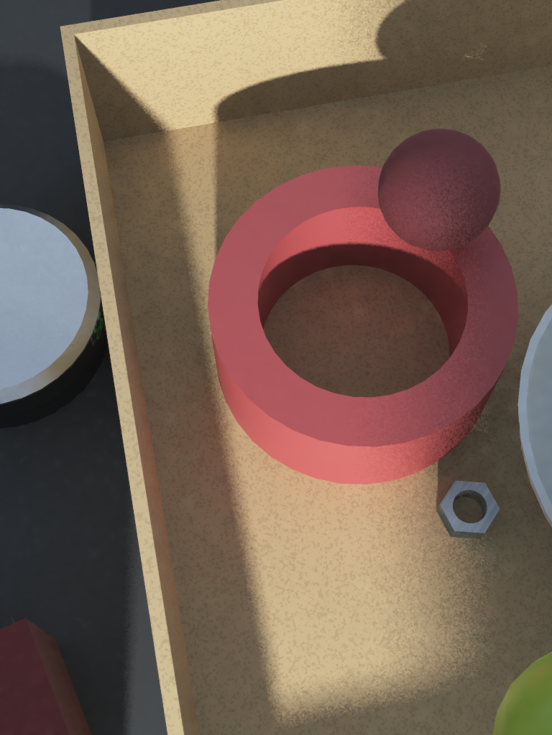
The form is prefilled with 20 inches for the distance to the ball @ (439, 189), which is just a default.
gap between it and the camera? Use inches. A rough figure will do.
15
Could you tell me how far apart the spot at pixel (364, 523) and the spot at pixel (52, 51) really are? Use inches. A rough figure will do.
10
